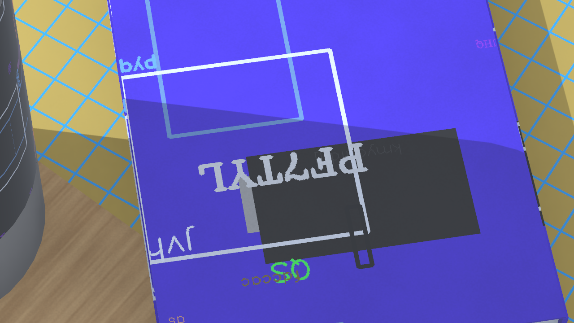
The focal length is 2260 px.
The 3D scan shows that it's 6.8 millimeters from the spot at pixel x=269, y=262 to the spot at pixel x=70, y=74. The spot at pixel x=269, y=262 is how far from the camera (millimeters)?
about 787 millimeters
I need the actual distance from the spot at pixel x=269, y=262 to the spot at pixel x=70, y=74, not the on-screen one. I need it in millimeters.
About 125 millimeters, going by the photo. Is 6.8 millimeters a typo?
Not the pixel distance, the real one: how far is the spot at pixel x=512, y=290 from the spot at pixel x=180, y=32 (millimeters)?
about 158 millimeters
